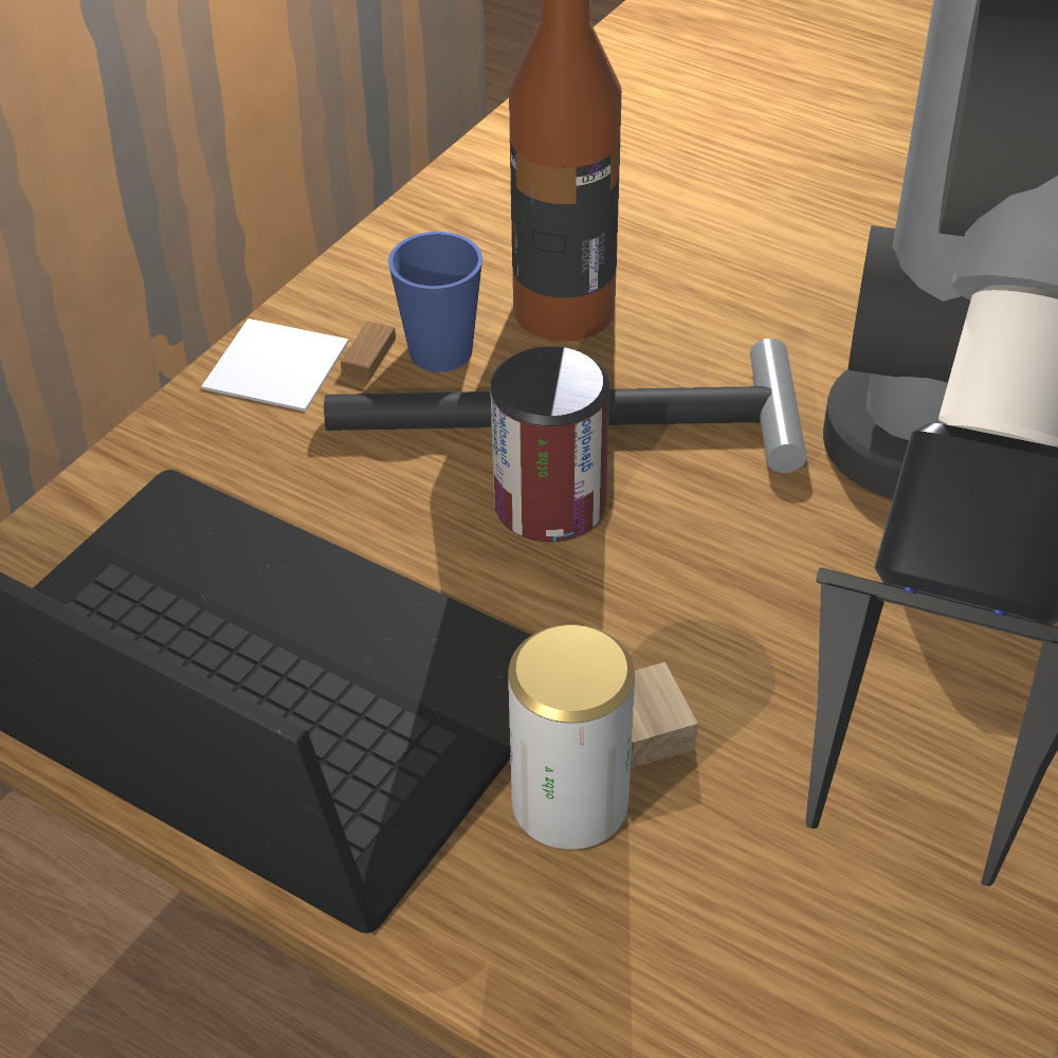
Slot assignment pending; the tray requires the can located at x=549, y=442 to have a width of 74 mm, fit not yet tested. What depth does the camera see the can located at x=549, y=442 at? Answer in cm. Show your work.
Actual span: about 7.2 cm
Endpoints: (492, 443), (607, 443)
Span in the image = 607 - 492 = 115 px
Focal length: about 1780 px
Depth = focal length * actual span / span in the image = 1780 * 7.2 / 115 = 111.4 cm
